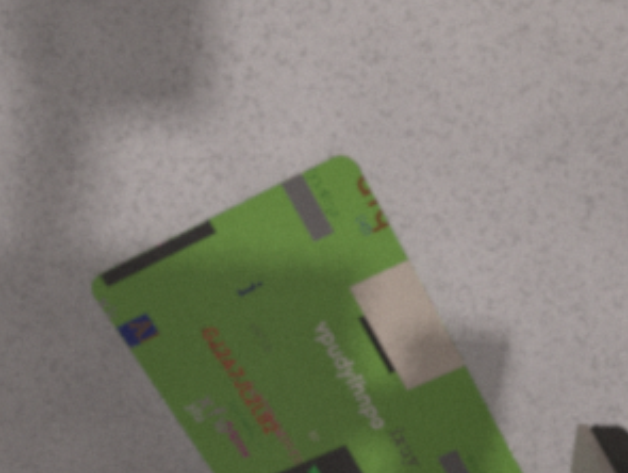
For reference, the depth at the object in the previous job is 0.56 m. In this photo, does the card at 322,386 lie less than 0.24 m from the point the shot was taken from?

Yes.

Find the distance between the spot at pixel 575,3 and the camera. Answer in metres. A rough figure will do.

About 0.13 m.

